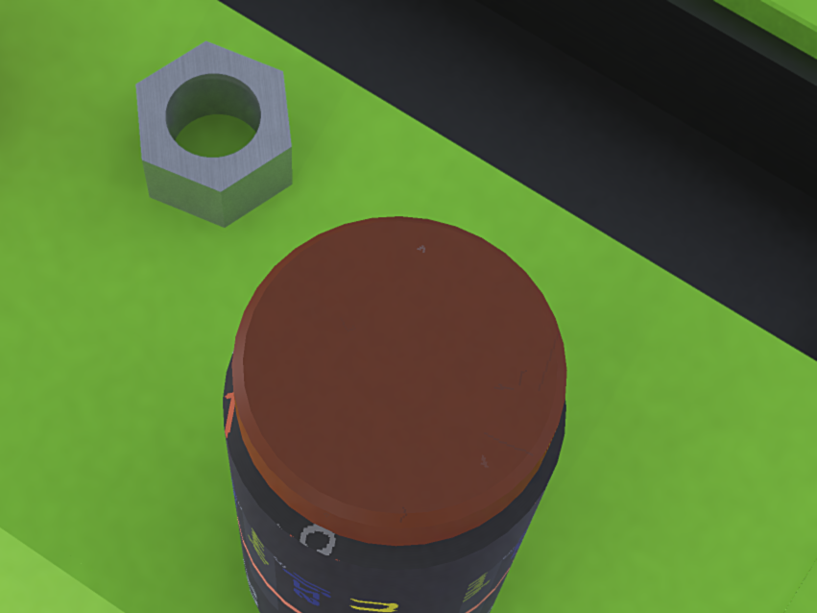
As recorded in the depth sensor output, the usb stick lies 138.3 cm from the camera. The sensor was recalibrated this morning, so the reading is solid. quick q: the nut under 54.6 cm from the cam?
Yes.

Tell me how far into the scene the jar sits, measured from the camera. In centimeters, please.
28.1 cm from the camera.

